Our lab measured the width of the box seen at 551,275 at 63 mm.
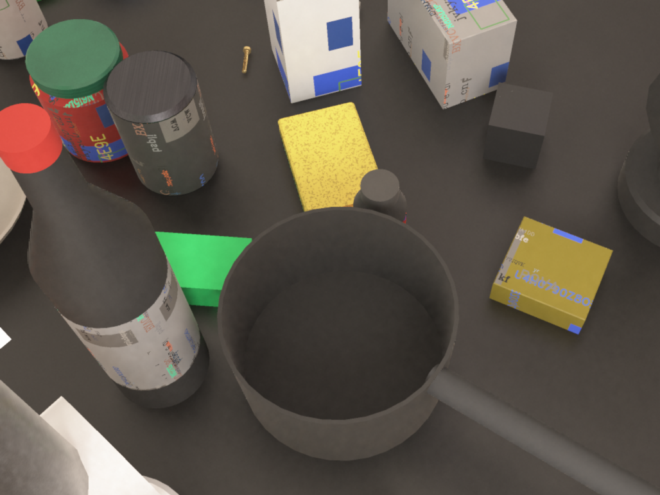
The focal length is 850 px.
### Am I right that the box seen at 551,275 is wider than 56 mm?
Yes

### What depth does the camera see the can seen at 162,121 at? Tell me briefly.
Along the camera's viewing axis, the can seen at 162,121 is 534 mm out.

